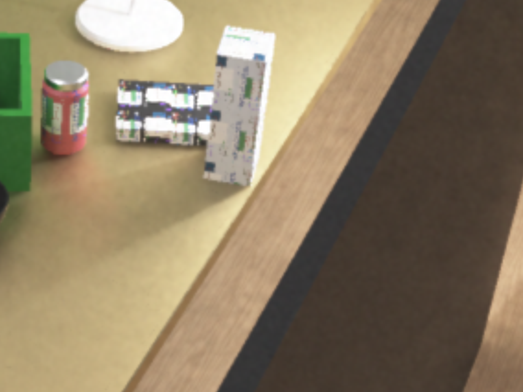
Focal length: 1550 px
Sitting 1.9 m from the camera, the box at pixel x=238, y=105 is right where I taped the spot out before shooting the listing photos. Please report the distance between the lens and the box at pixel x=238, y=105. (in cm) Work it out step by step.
Depth = 190.0 cm (your figure)
Answer: 190.0 cm
